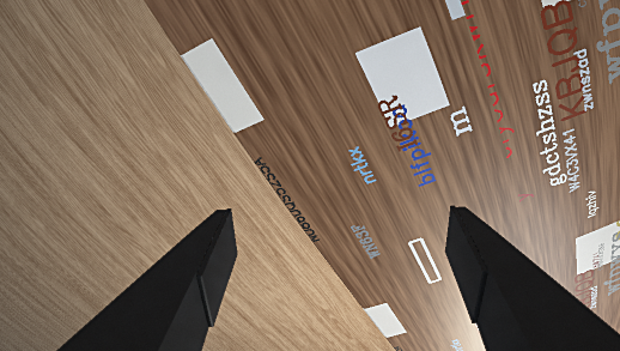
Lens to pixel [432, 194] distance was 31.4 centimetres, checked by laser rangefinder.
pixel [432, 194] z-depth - 31.4 centimetres
